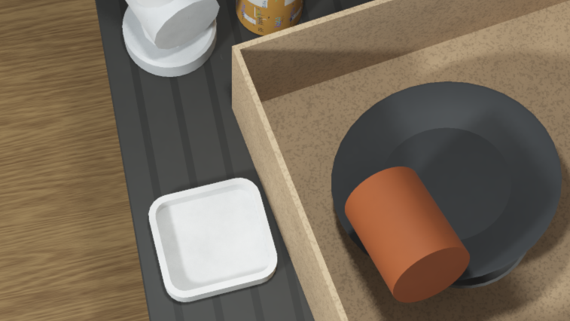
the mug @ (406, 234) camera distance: 1065 mm
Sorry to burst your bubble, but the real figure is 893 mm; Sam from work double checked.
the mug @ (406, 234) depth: 893 mm
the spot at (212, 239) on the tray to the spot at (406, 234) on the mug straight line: 240 mm
